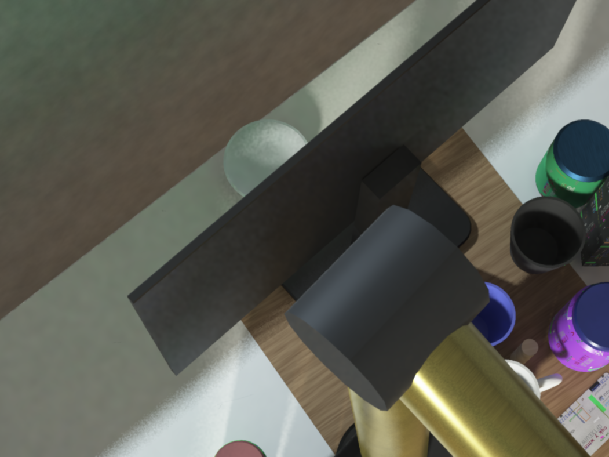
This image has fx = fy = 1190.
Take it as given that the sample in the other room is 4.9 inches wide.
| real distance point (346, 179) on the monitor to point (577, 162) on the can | 13.8 inches |
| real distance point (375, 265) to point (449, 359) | 2.9 inches |
